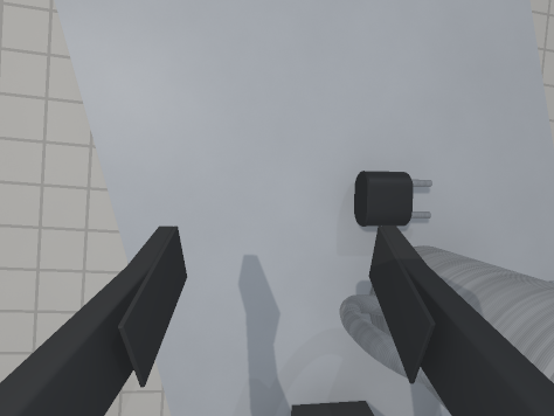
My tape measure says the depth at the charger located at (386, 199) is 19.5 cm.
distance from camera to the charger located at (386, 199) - 19.5 cm
